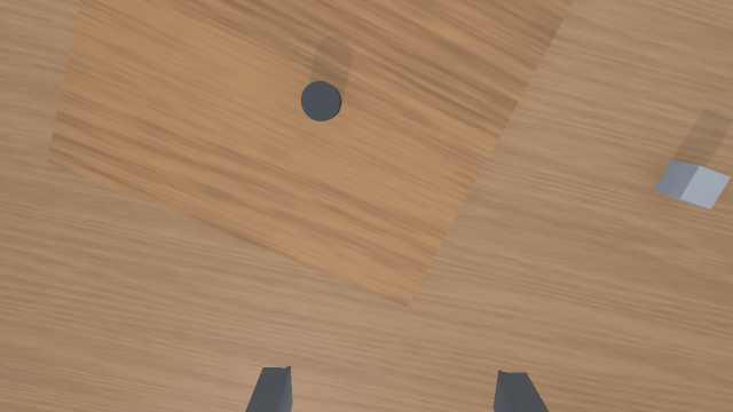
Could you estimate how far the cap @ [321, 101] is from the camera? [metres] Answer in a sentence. Relative to the camera, the cap @ [321, 101] sits at a depth of 0.198 m.
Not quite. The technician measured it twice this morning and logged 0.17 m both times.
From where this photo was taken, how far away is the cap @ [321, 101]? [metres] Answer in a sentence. The distance from the camera to the cap @ [321, 101] is 0.17 m.
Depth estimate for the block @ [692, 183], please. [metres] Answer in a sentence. The block @ [692, 183] is at a depth of 0.179 m.
